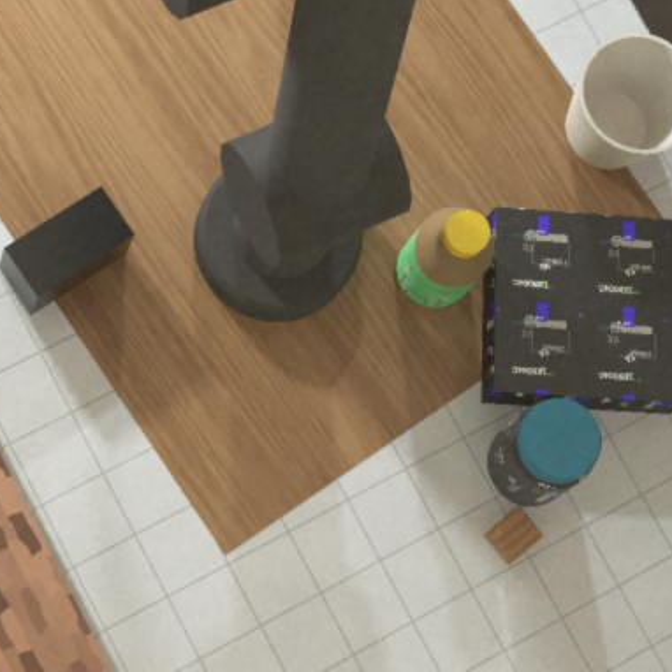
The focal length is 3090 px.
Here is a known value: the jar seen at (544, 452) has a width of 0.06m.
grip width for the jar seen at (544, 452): 0.06m
